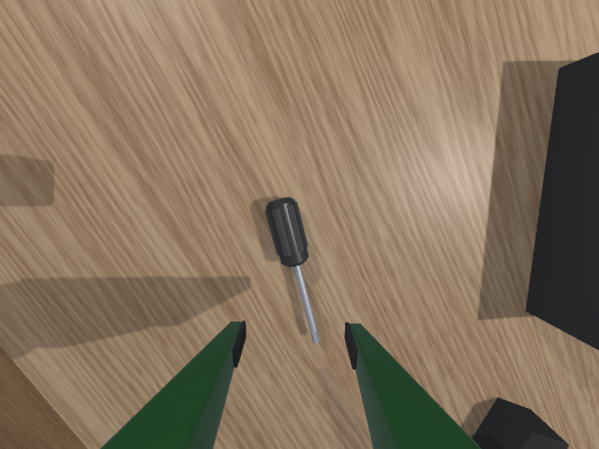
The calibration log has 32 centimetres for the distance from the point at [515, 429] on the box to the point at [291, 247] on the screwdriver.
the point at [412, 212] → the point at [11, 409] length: 230 centimetres
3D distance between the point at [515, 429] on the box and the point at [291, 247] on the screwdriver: 32 centimetres
